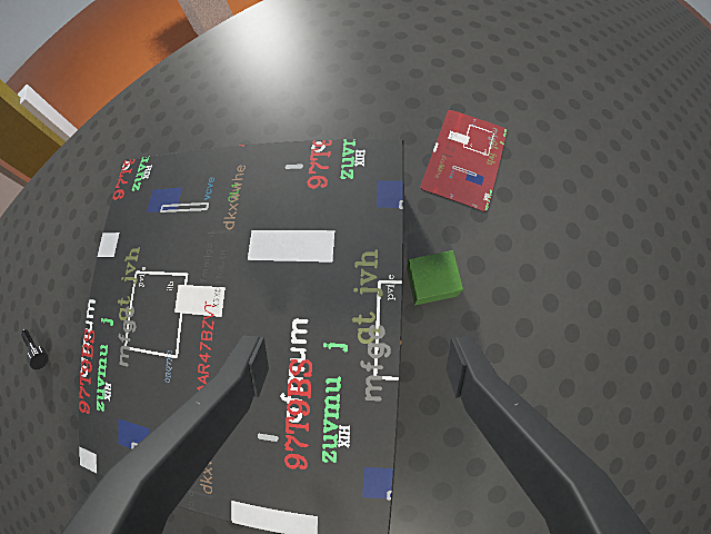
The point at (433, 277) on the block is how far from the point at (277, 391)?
115 mm
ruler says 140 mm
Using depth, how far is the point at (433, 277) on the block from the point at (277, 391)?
140 mm
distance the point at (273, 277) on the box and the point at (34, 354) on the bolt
342 mm
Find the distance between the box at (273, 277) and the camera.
221 mm
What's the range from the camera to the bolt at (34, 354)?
279 mm
